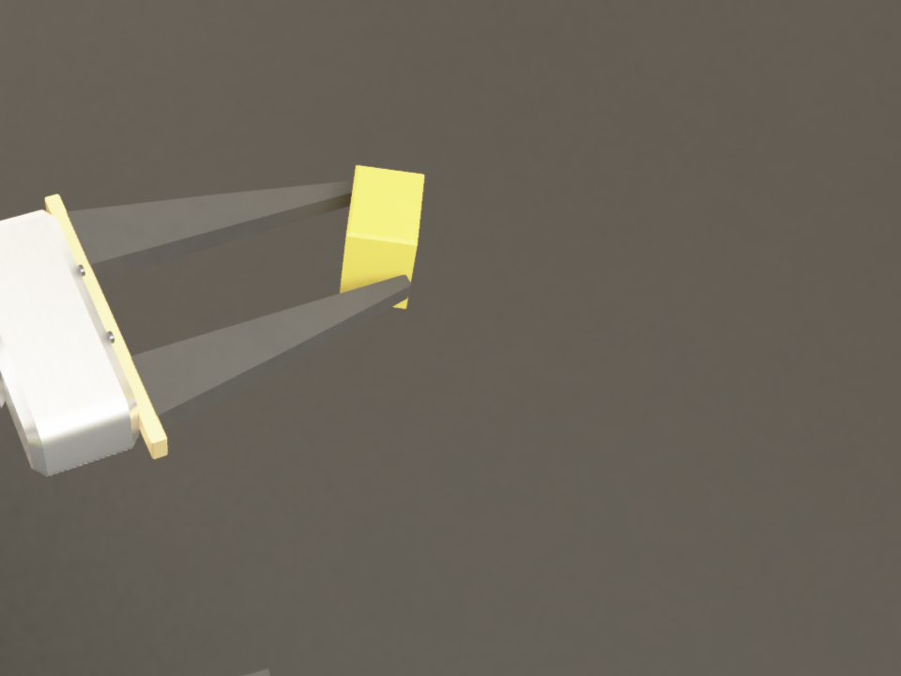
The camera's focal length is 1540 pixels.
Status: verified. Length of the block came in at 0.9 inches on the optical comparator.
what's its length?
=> The overall length of the block works out to 0.9 inches.
